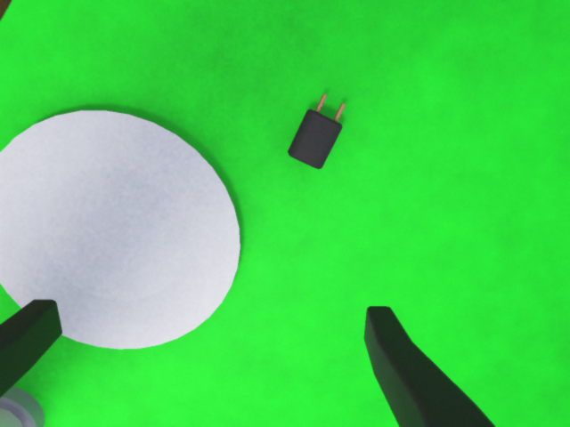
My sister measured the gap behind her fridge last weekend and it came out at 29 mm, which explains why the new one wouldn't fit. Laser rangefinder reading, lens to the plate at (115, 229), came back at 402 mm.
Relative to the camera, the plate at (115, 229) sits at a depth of 402 mm.
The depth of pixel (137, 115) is 373 mm.
